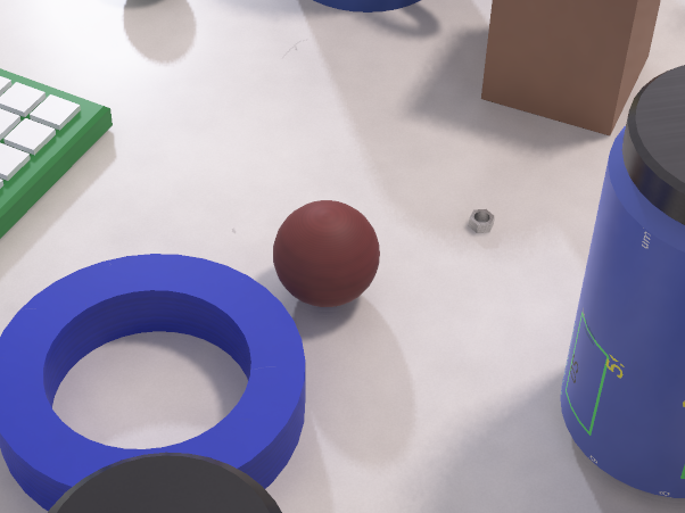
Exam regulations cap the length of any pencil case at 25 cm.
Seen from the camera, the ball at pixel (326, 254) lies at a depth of 53.3 cm.
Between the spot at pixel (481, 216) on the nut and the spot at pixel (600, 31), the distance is 9.7 cm.
